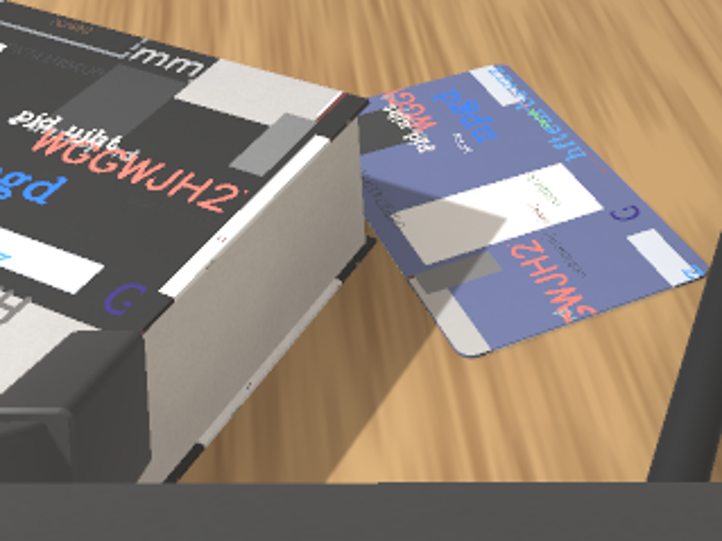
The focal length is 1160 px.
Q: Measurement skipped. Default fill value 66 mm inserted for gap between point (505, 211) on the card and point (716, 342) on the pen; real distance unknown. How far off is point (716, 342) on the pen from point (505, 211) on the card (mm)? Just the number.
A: 58
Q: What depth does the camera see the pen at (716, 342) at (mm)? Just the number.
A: 194
